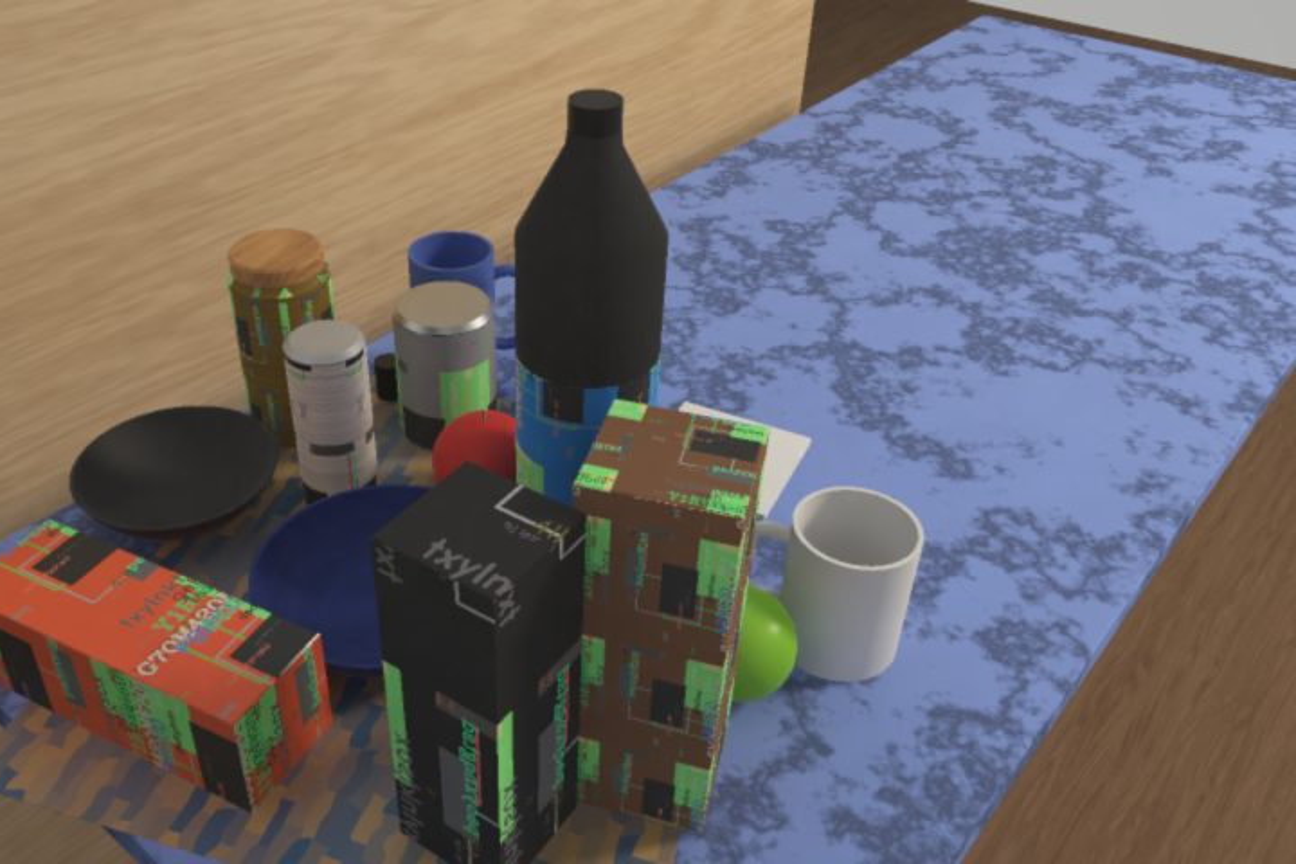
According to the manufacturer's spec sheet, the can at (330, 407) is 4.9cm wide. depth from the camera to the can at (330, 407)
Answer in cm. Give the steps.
Actual size = 4.9 cm (your figure)
Opposite edges: (294, 415), (369, 404)
Size in the image = √((369 - 294)² + (415 - 404)²) = 76 px
Focal length ≈ 1210 px
Depth = focal length · actual size / size in the image = 1210 · 4.9 / 76 = 78.0 cm
